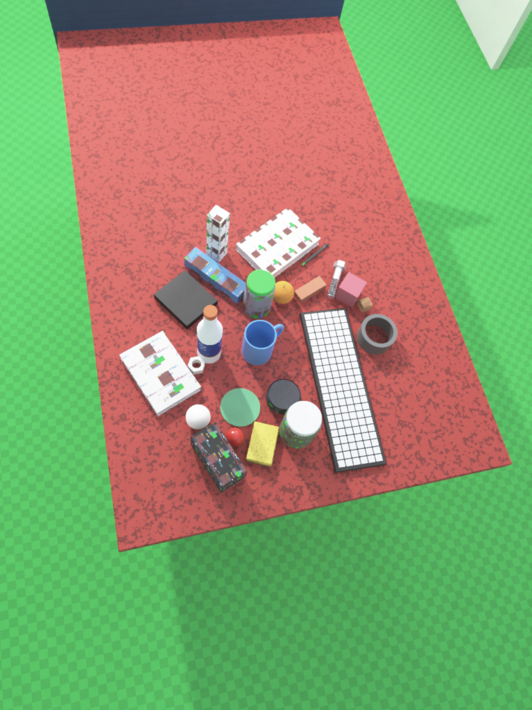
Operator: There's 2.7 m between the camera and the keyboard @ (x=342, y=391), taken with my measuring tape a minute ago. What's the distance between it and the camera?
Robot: 2.7 m
